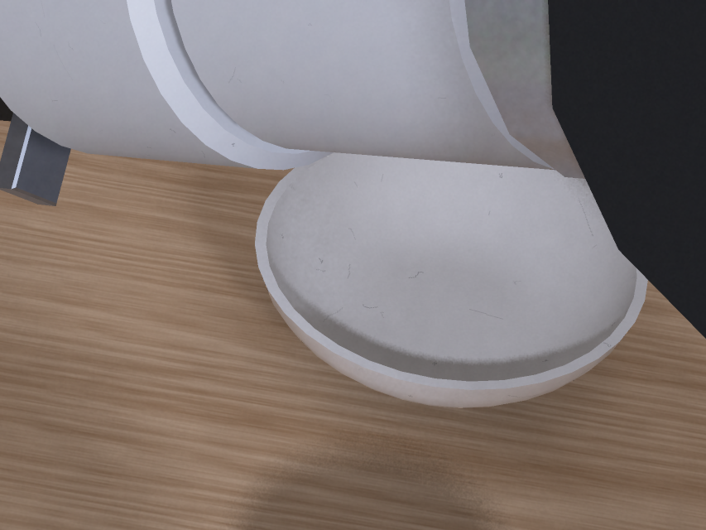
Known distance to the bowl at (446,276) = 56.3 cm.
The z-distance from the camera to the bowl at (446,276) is 56.3 cm.
